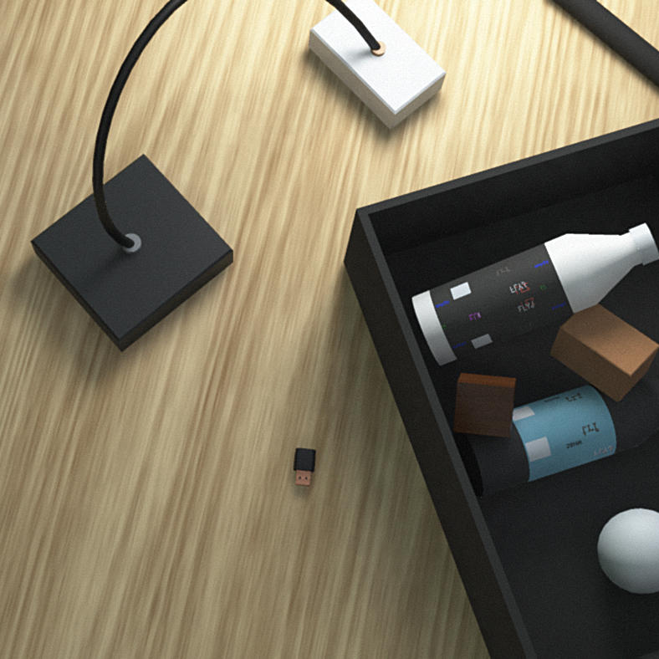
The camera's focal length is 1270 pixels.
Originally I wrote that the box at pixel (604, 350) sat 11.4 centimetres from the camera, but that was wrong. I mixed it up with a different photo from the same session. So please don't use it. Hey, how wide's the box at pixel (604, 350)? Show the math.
Distance ≈ 100.9 cm
Endpoints: (565, 322), (642, 376)
Size in pixels = √((642 - 565)² + (376 - 322)²) = 94 px
Physical size = distance × size in pixels / focal length = 100.9 × 94 / 1270 = 7.5 cm
